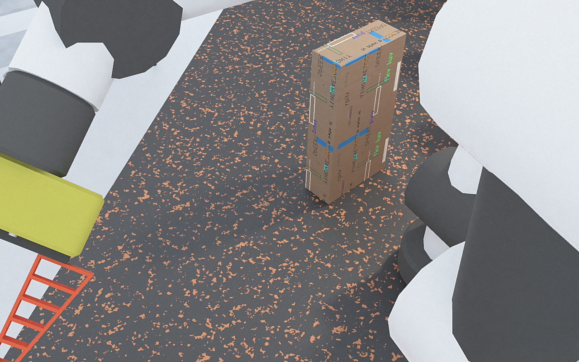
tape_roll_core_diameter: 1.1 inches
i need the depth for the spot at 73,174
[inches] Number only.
79
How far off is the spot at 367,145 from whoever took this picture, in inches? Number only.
28.1
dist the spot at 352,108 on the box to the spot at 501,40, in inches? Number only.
15.7
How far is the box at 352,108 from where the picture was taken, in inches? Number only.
25.6
